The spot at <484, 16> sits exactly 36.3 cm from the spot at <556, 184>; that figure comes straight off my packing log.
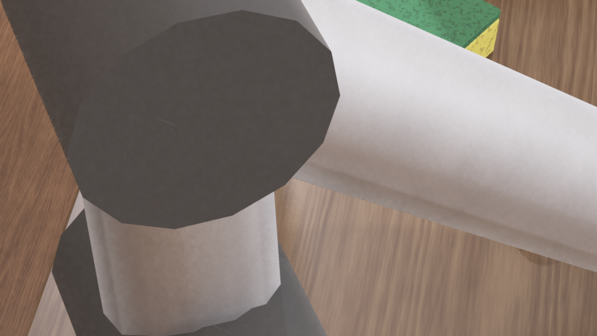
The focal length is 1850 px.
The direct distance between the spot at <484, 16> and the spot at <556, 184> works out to 36.3 cm.
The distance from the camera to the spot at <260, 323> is 68.2 cm.
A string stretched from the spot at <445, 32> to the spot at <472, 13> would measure 2.5 cm.
